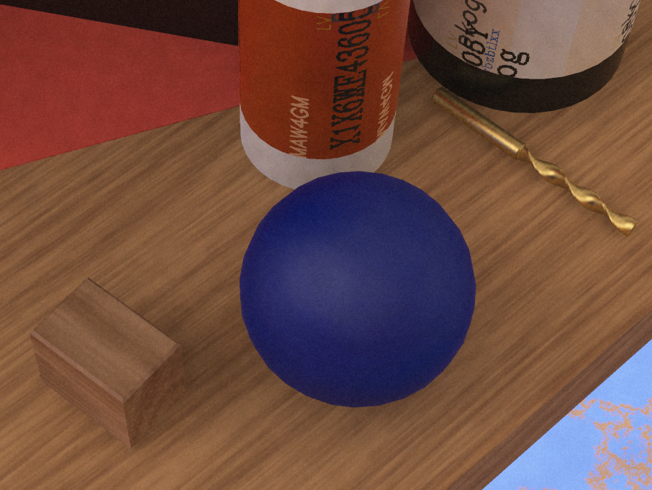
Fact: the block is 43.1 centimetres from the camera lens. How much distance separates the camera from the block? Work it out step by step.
Distance from the camera = 43.1 cm (your figure)
So the depth is 43.1 cm.
